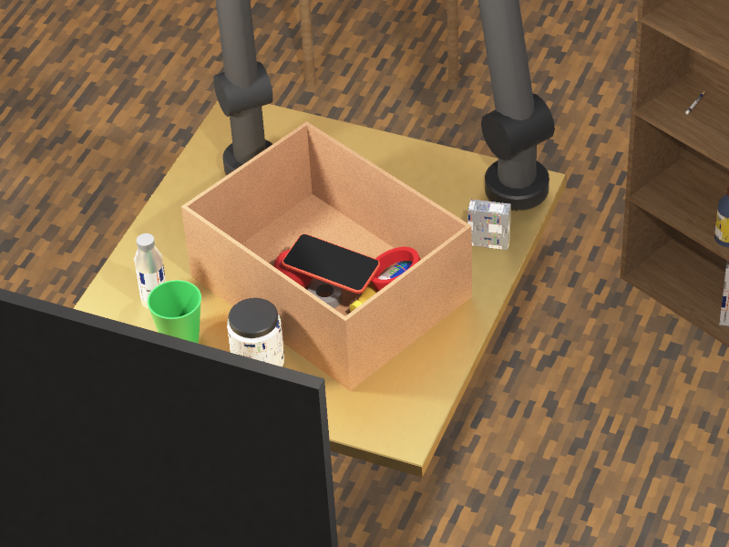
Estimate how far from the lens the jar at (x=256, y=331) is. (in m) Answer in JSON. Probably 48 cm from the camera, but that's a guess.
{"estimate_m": 3.37}

